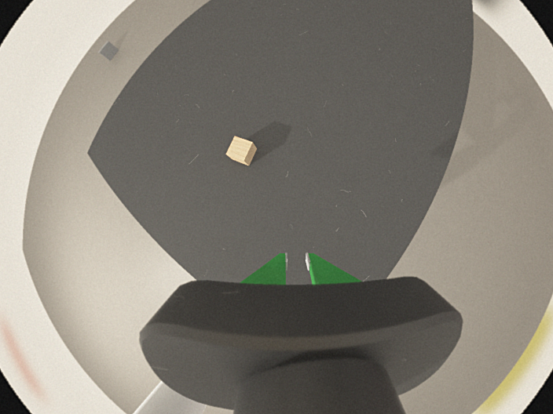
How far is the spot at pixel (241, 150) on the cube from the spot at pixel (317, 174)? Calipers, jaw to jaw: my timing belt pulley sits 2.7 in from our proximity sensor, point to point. Roughly 3.8 in.
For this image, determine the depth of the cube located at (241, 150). Roughly 9 in.
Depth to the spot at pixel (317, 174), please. Roughly 9.5 in.
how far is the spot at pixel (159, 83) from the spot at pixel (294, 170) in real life Roughly 12.1 in.
